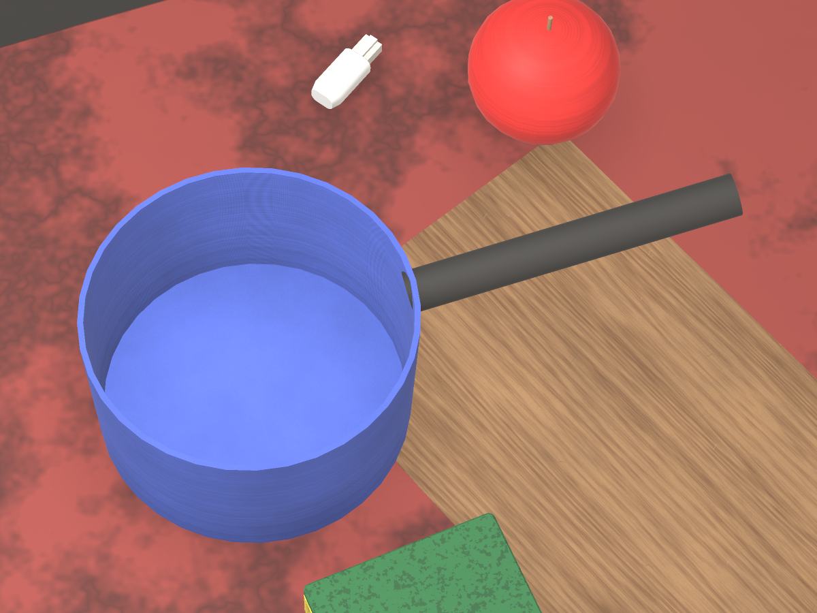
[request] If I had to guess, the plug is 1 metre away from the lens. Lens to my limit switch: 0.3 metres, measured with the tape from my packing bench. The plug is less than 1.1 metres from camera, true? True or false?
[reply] False.
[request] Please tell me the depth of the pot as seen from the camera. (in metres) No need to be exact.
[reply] About 1.3 metres.
